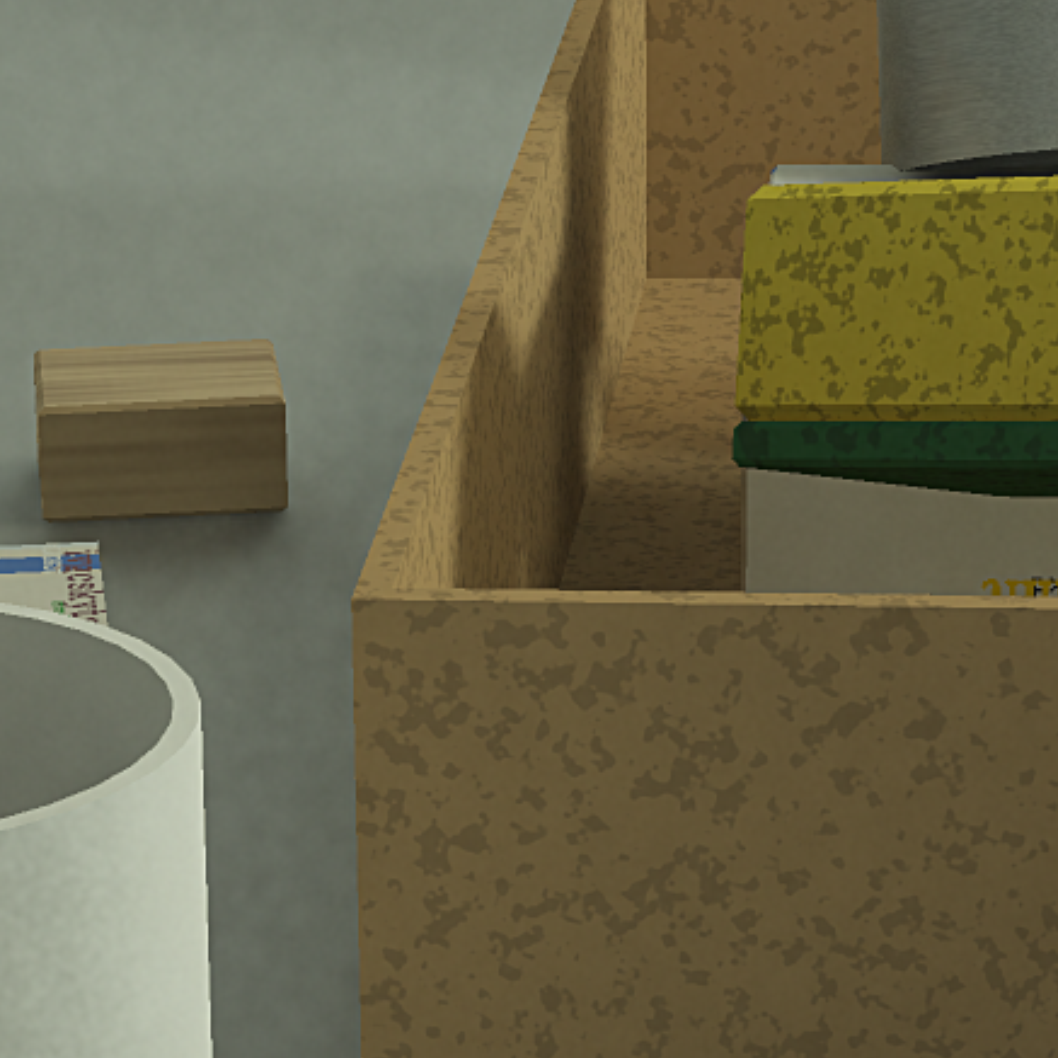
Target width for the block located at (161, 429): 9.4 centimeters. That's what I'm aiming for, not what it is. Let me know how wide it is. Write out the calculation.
Depth ≈ 101.8 cm
Endpoints: (36, 436), (285, 424)
Apparent span = √((285 - 36)² + (436 - 424)²) = 249 px
Focal length ≈ 6280 px
Real span = depth × apparent span / focal length = 101.8 × 249 / 6280 = 4.0 cm
